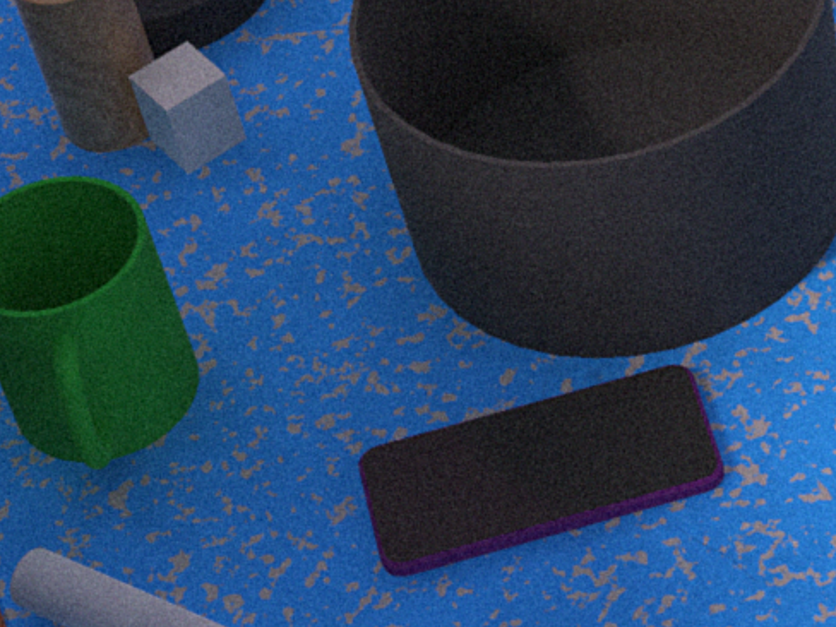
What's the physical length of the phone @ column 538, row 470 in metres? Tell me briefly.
Roughly 0.14 meters.
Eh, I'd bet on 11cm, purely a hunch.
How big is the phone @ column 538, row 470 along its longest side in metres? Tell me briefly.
close to 0.14 meters
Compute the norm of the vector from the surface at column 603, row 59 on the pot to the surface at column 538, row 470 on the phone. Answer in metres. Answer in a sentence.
I get 0.25 meters.
